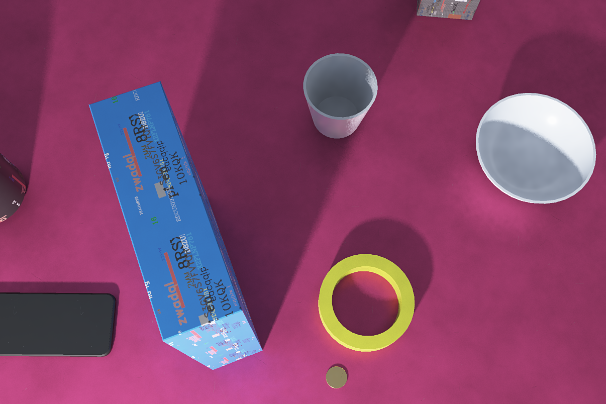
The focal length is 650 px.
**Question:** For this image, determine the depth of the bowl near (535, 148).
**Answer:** roughly 78.4 centimeters

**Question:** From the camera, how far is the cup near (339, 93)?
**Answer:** roughly 79.9 centimeters

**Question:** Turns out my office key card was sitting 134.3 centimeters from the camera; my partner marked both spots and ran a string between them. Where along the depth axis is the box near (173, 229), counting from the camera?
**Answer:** roughly 46.6 centimeters

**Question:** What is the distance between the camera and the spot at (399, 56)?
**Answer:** roughly 82.8 centimeters

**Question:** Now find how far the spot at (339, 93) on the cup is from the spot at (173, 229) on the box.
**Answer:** roughly 39.2 centimeters

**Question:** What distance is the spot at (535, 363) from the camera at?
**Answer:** roughly 70.8 centimeters

